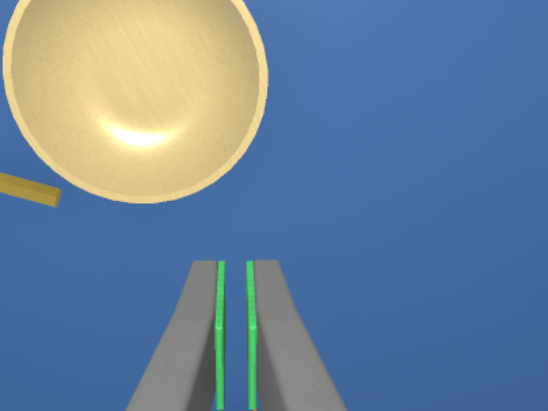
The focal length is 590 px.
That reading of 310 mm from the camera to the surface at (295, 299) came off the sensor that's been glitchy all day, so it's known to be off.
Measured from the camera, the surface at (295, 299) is 280 mm away.
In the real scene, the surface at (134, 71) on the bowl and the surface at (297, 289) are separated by 123 mm, point to point.
